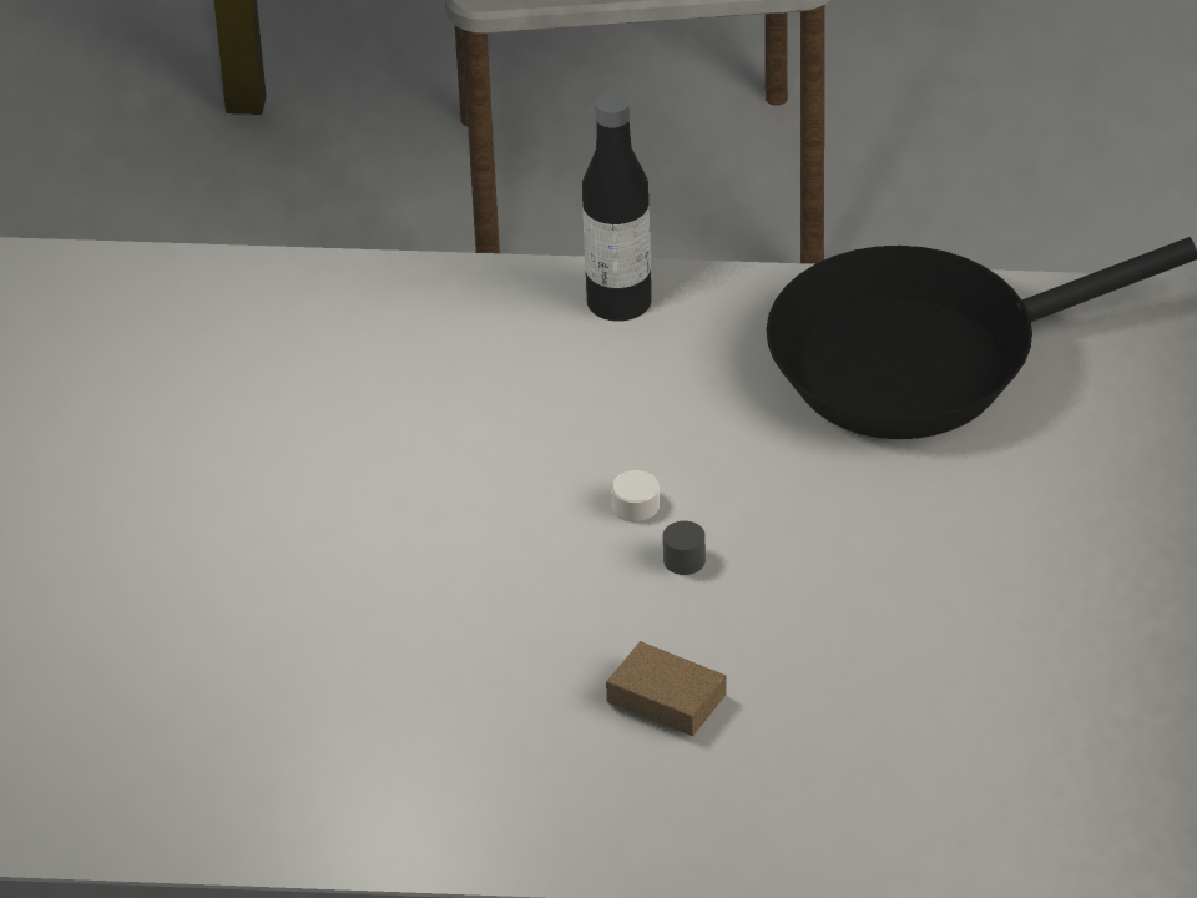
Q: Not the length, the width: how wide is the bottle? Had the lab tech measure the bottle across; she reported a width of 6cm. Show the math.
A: Physical size ~ 6.0 cm (as stated)
No estimate is needed, so the answer is 6.0 cm.
